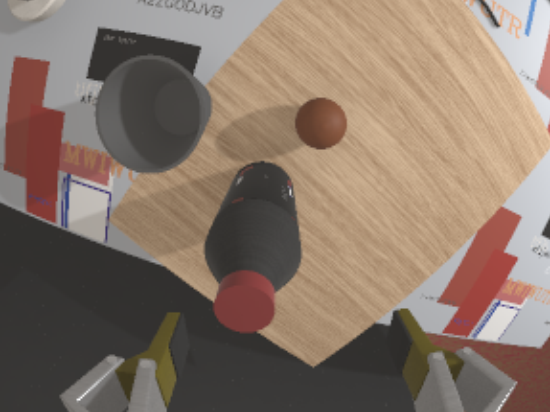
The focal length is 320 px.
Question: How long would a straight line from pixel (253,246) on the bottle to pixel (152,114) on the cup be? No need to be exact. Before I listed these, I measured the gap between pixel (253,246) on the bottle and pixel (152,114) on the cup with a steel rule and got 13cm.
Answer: 13cm

